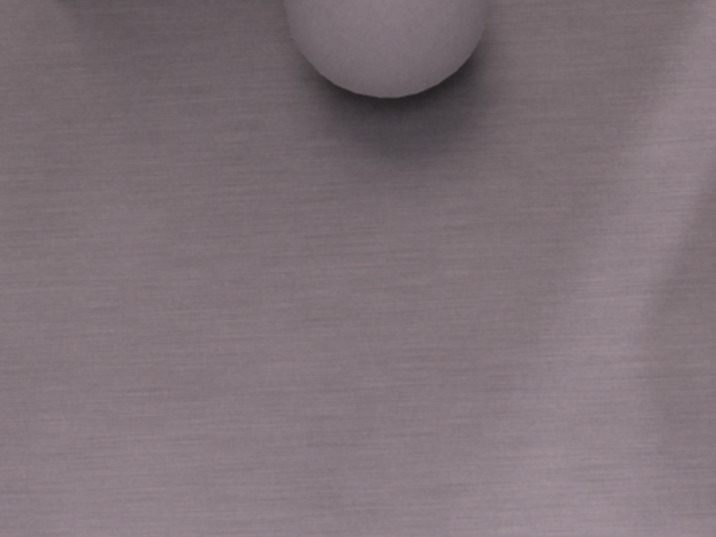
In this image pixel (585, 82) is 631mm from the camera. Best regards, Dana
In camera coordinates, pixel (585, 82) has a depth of 631mm.
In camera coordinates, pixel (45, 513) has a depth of 602mm.
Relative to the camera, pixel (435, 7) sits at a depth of 603mm.
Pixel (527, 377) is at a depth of 605mm.
